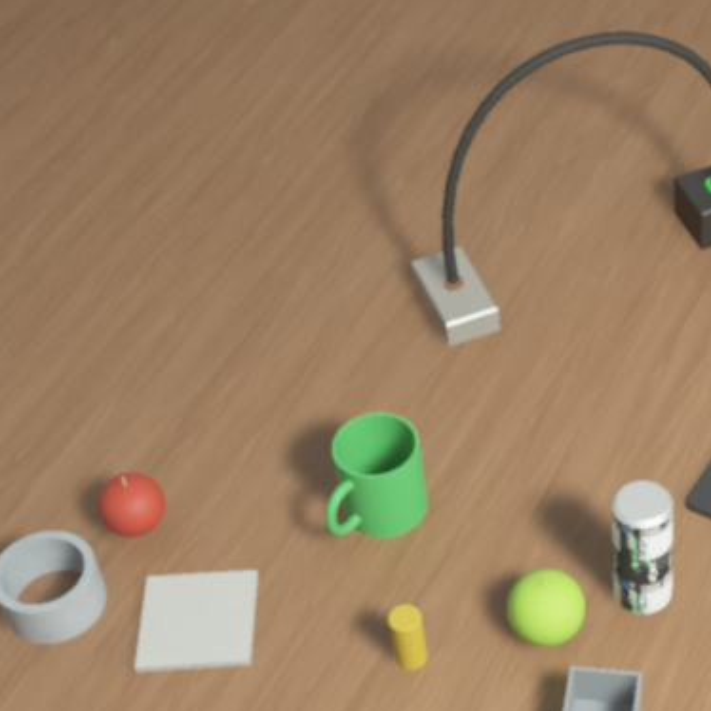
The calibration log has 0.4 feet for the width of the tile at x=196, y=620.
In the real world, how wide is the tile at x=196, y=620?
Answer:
0.4 feet
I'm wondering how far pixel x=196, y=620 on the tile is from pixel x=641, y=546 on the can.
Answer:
1.6 feet
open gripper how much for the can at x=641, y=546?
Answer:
0.2 feet
